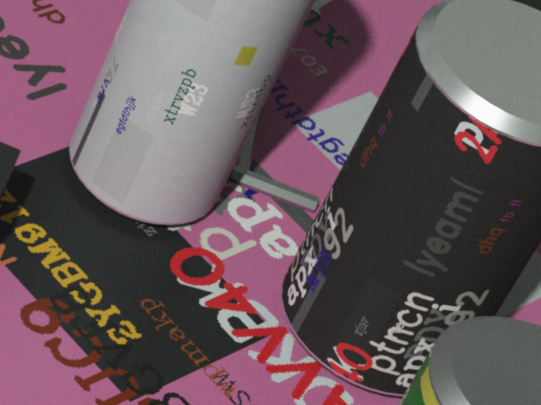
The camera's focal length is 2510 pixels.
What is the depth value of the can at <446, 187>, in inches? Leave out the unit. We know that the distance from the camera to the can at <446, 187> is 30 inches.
30
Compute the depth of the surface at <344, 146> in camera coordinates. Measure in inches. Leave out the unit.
35.9
